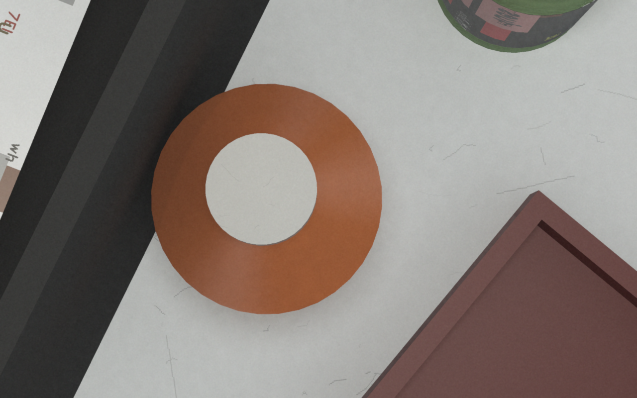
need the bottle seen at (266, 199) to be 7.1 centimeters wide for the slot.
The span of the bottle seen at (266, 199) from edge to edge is 6.8 centimeters.
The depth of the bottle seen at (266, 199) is 54.2 centimeters.
